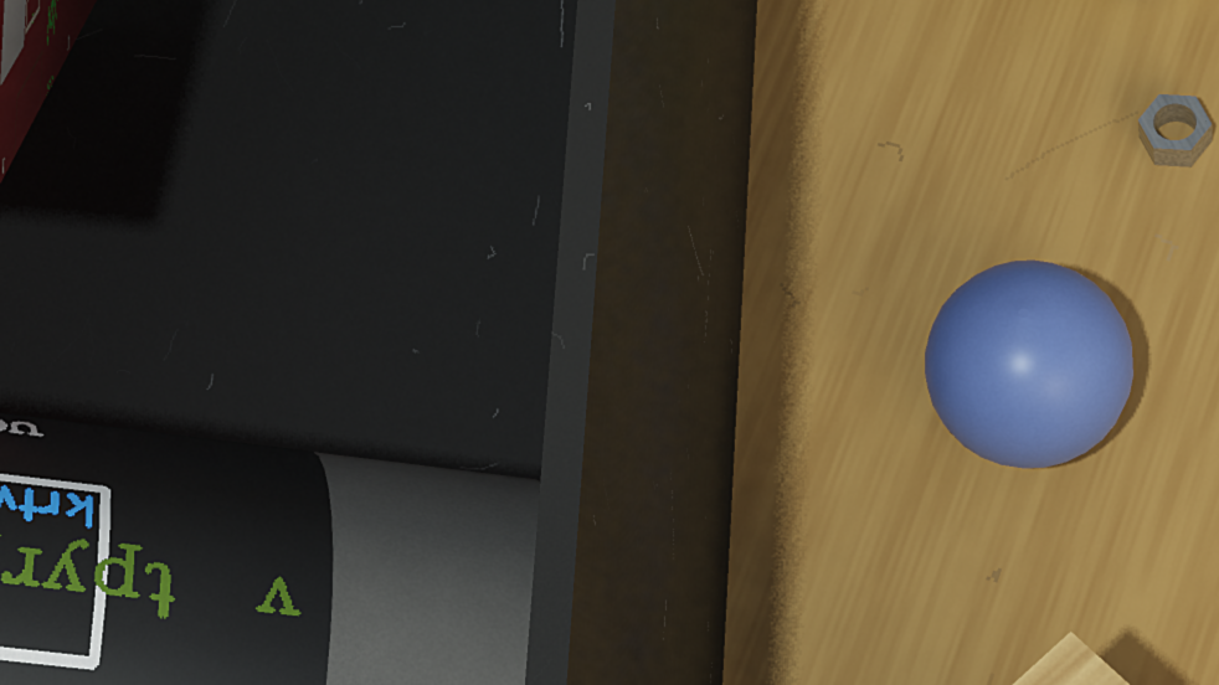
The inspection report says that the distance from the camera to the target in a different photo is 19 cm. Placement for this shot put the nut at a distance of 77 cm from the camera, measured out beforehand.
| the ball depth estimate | 71 cm |
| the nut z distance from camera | 77 cm |
